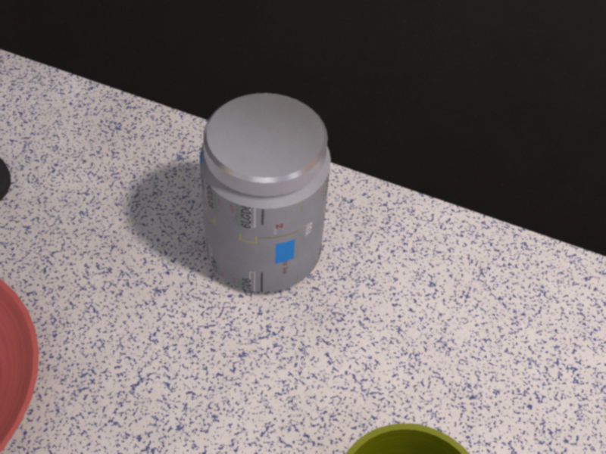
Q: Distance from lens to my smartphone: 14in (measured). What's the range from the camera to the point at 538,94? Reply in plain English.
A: The point at 538,94 has a depth from the camera of 33.6in.
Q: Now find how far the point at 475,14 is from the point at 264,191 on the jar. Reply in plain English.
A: As the crow flies, the point at 264,191 on the jar to the point at 475,14 is 17.6in.
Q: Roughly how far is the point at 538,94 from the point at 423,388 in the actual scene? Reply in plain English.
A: Straight-line distance, the point at 538,94 to the point at 423,388: 18in.
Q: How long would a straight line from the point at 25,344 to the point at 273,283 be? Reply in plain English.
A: The straight-line distance between the point at 25,344 and the point at 273,283 is 5.8in.
